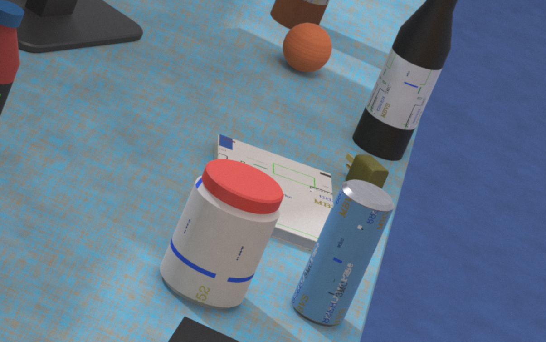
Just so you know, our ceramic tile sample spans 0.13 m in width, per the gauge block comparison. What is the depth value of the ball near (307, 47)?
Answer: About 3.11 m from the camera.
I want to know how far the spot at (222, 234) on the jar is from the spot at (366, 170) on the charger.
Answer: Around 0.44 m.
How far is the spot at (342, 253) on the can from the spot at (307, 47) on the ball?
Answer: 0.63 m or so.
